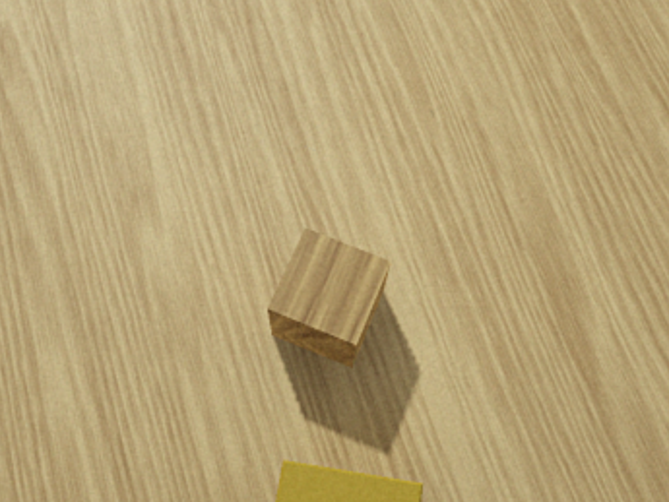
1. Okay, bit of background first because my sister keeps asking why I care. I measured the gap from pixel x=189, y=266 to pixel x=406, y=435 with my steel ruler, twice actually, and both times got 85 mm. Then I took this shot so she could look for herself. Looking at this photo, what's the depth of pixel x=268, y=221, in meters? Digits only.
0.256
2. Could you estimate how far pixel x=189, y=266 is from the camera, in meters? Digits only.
0.25
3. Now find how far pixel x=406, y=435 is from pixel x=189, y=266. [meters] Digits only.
0.085
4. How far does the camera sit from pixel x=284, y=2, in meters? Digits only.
0.289
